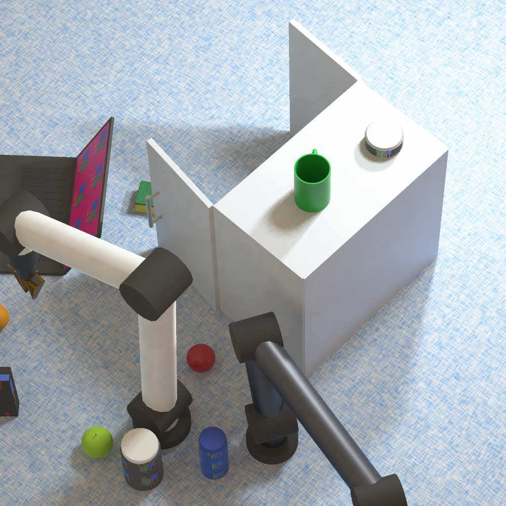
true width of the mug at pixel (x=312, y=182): 0.08 metres
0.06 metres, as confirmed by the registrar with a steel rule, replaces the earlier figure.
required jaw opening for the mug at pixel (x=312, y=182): 0.06 metres
